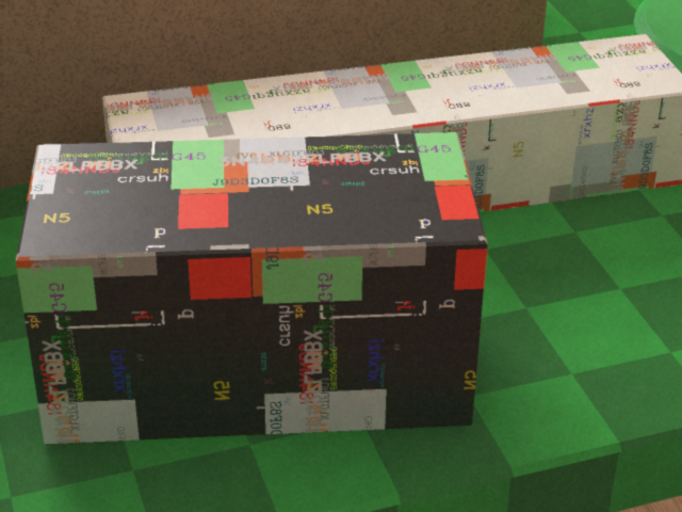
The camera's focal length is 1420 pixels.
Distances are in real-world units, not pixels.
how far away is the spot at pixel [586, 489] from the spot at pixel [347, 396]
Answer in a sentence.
My estimate is 78 millimeters.

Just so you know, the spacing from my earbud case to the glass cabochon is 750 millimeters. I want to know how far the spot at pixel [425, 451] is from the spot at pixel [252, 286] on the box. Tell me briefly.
Just about 75 millimeters.

